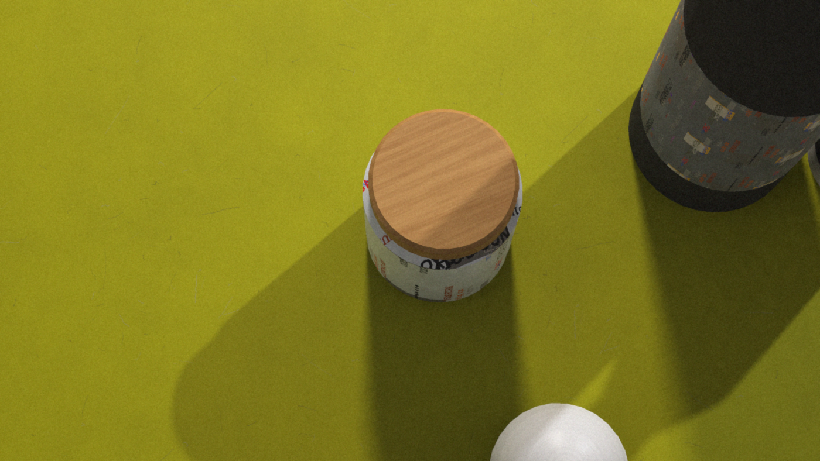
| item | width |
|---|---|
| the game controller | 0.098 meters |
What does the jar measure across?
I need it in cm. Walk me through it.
Depth ≈ 67.4 cm
Endpoints: (364, 205), (520, 205)
Apparent size = 520 - 364 = 156 px
Focal length ≈ 1460 px
Physical size = depth · apparent size / focal length = 67.4 · 156 / 1460 = 7.2 cm
